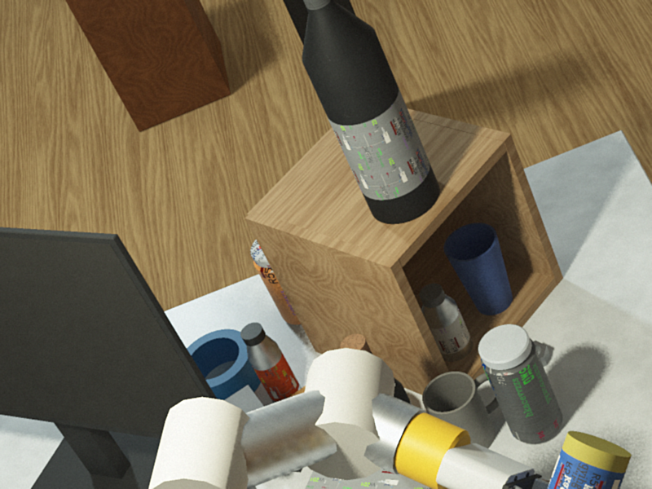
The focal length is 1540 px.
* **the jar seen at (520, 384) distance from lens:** 1.77 m
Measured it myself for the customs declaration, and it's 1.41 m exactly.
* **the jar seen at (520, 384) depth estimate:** 1.41 m
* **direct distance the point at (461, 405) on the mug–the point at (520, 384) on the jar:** 0.11 m
